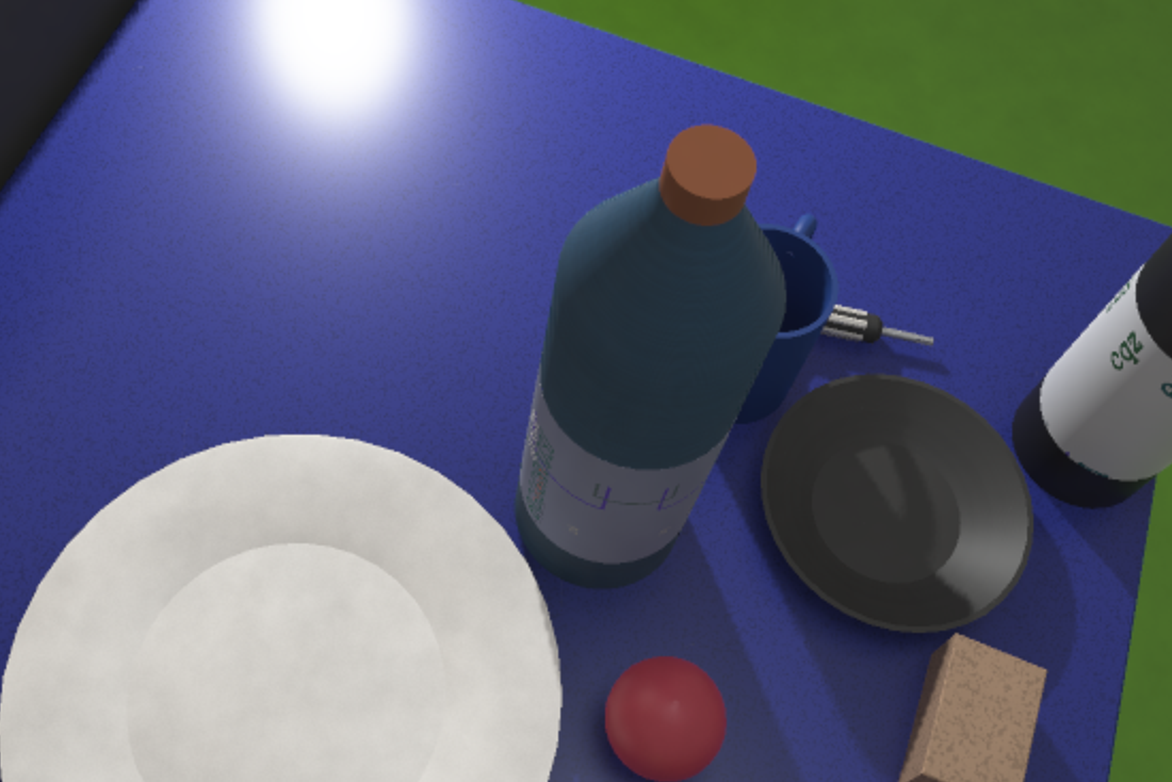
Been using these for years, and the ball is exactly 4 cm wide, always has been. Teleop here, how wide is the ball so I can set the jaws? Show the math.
Actual span = 4.0 cm (as stated)
No estimate is needed, so the answer is 4.0 cm.
